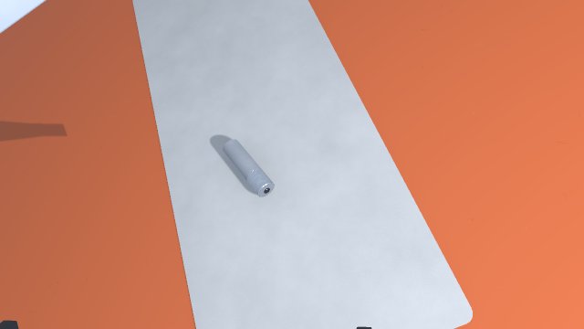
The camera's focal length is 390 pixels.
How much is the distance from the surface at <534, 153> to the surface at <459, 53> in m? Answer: About 0.117m.
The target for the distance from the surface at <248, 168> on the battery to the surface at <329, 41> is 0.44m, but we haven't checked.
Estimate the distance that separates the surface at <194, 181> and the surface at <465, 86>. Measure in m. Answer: About 0.276m.
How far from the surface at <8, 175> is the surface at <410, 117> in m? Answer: About 0.482m.
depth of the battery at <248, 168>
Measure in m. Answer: About 0.361m.
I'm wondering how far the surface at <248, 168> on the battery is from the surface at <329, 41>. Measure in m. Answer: About 0.168m.
